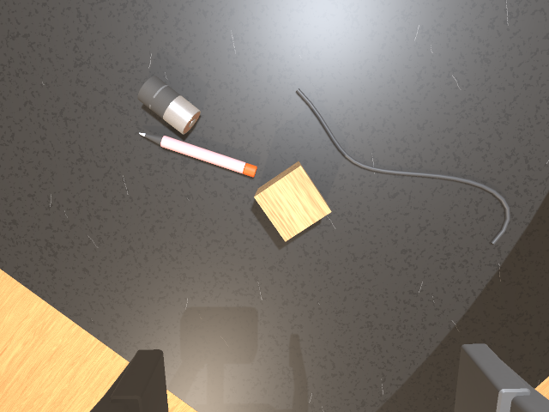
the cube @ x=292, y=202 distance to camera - 39 cm
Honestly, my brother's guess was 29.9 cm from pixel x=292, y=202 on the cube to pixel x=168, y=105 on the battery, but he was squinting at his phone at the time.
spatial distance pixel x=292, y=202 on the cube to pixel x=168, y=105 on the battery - 16.8 cm
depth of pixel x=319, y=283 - 46.9 cm
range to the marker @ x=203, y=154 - 42.8 cm
